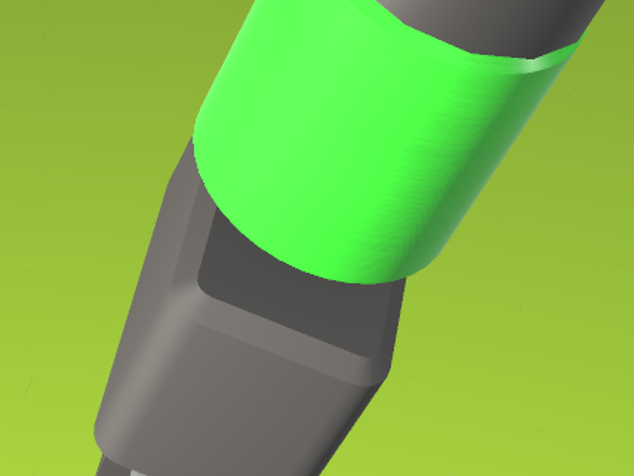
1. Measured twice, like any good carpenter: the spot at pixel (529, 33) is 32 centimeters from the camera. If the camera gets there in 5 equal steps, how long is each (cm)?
6.4 centimeters
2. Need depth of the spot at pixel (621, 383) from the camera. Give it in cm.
~174.5 centimeters
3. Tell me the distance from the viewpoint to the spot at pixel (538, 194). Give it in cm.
~193.5 centimeters
